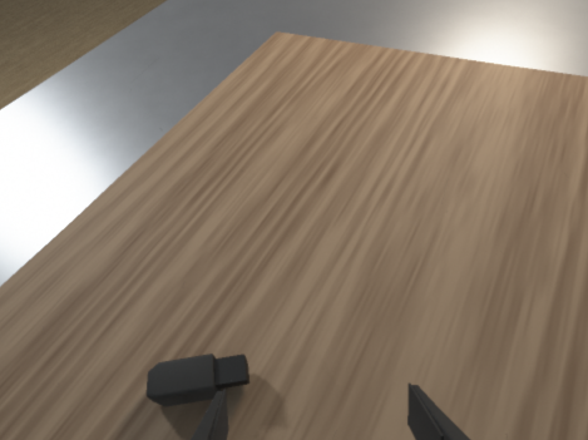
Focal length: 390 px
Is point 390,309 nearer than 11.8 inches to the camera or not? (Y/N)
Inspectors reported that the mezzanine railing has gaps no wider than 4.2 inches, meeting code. Y
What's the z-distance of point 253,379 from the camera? 7.9 inches
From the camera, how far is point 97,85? 16.8 inches
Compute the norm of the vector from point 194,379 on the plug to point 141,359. 1.8 inches
